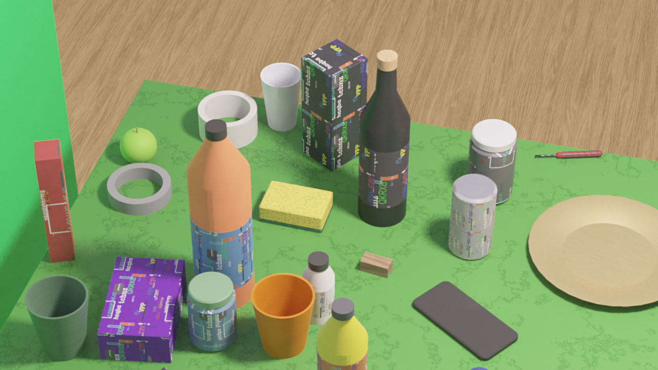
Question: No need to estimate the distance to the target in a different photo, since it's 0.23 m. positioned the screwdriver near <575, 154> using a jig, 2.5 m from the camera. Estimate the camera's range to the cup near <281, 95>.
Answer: 2.5 m.

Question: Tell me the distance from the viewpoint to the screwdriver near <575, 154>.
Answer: 2.5 m.

